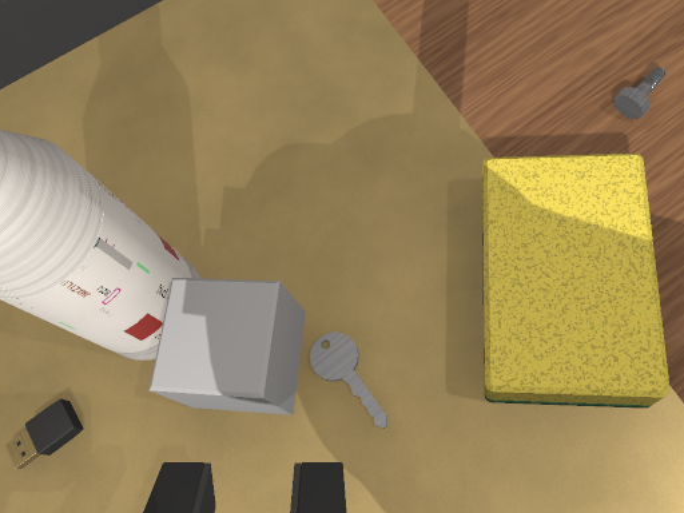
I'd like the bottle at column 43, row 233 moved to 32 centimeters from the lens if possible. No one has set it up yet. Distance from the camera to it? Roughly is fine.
Approx. 20 centimeters

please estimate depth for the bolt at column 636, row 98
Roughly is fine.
Approx. 28 centimeters

